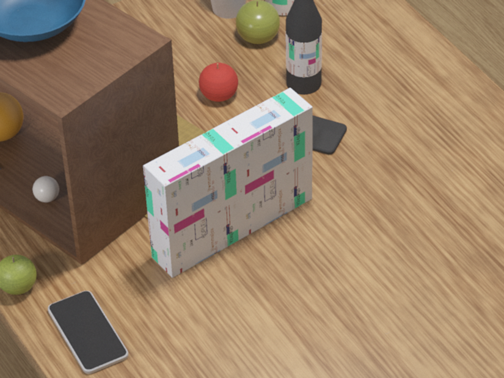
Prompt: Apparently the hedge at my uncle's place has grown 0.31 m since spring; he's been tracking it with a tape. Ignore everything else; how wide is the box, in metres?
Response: 0.29 m

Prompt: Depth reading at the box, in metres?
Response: 2.63 m

